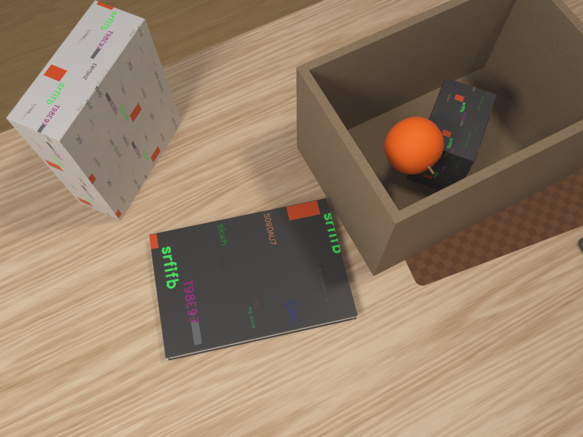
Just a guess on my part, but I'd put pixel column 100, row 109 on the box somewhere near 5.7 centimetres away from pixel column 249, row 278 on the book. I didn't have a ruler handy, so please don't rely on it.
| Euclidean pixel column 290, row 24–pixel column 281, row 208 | 30.1 centimetres |
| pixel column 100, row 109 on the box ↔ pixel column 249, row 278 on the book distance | 24.9 centimetres |
